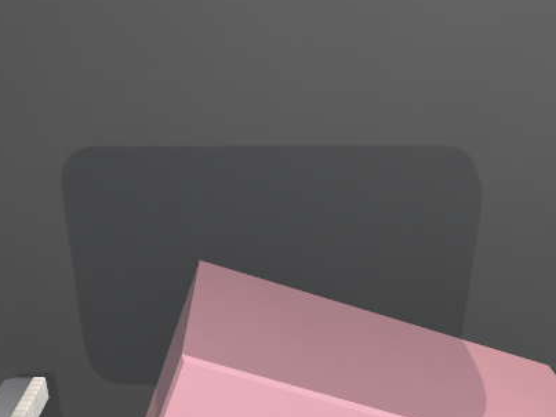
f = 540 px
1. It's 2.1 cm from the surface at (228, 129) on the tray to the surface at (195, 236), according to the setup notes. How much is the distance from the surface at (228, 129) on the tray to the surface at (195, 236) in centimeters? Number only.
2.1
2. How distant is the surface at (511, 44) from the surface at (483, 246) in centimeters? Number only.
3.5
